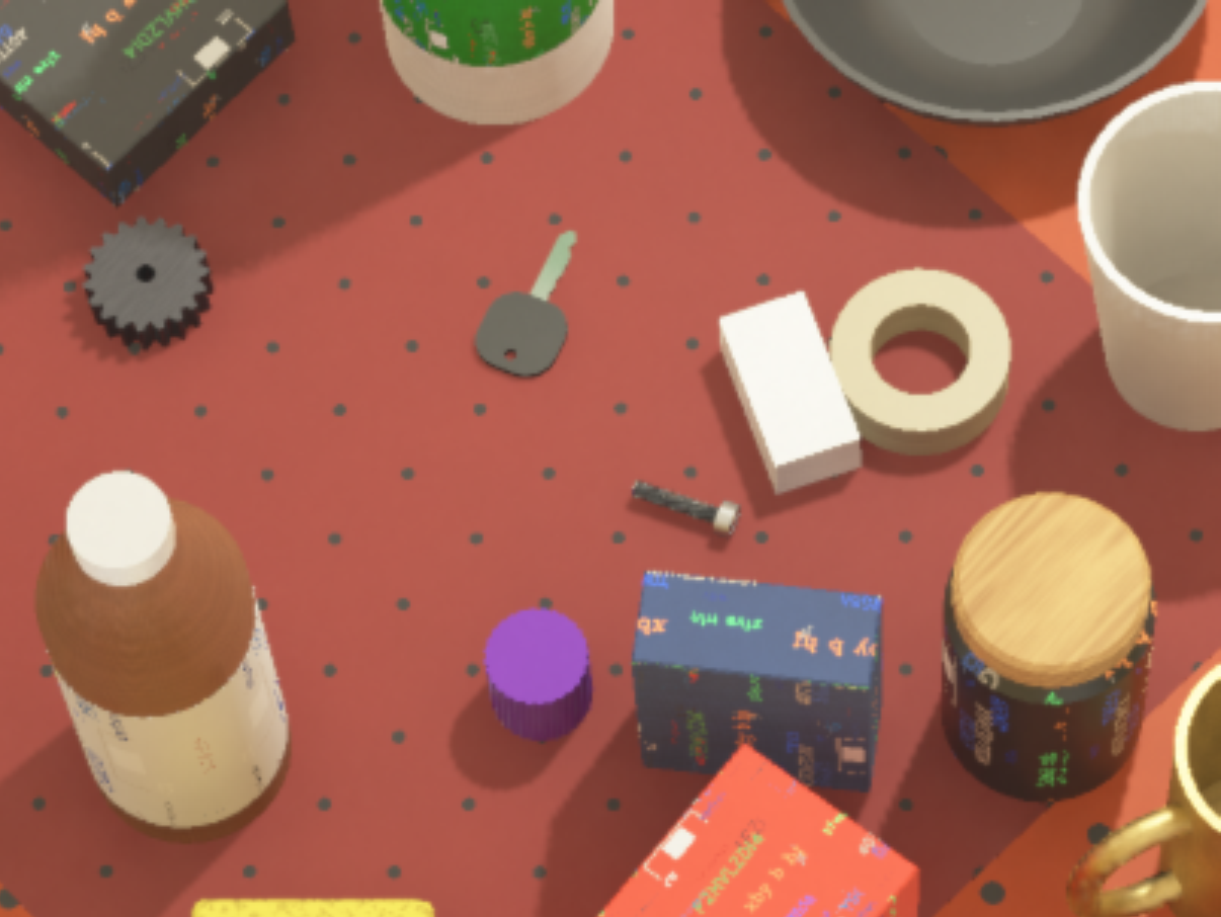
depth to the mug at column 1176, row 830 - 1.59 m
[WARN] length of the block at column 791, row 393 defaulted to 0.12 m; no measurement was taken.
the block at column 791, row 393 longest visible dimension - 0.06 m
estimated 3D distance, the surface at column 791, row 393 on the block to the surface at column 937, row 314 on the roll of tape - 0.06 m
